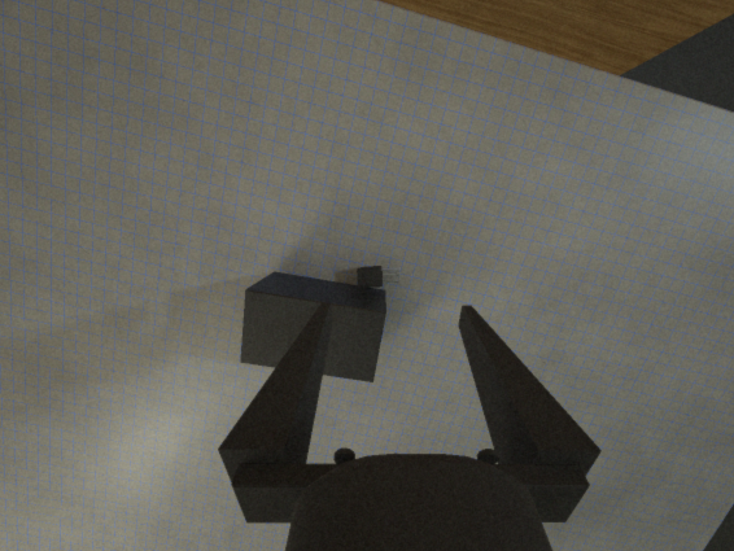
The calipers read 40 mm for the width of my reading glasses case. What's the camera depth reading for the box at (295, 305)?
210 mm from the camera.
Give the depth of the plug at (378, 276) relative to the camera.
Estimated at 248 mm.
